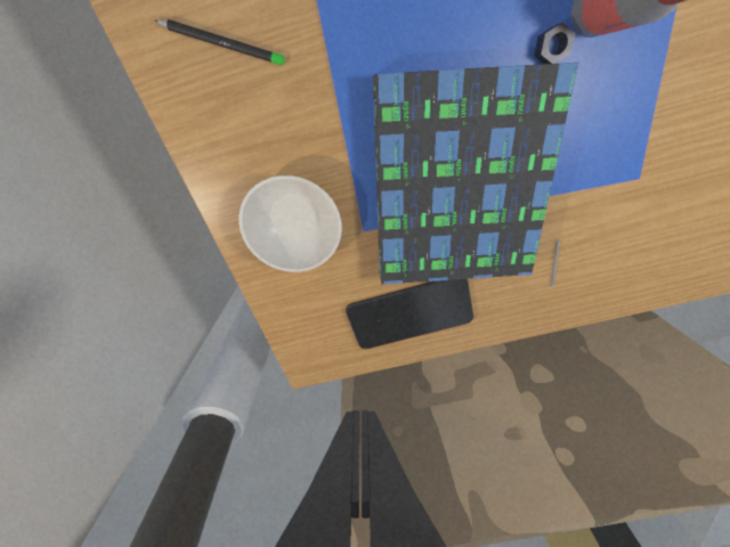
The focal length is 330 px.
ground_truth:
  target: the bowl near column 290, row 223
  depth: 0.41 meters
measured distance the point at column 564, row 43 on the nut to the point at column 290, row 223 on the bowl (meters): 0.35
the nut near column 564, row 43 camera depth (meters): 0.33
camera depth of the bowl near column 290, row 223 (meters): 0.41
